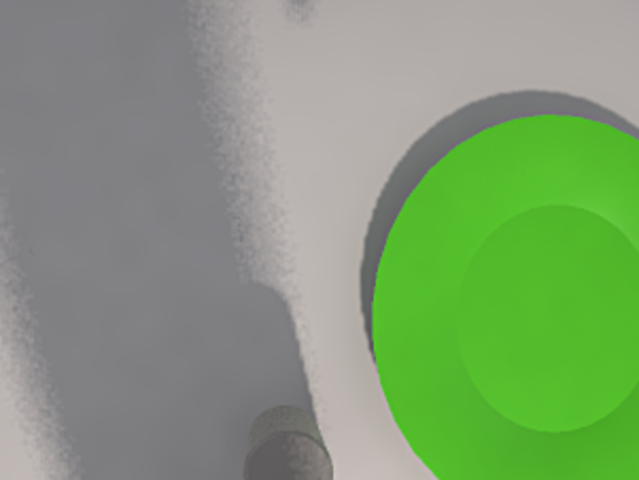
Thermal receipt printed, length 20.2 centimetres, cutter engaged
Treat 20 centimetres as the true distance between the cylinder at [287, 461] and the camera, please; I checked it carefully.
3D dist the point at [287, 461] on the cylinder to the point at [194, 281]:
8.8 centimetres
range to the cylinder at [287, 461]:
20 centimetres
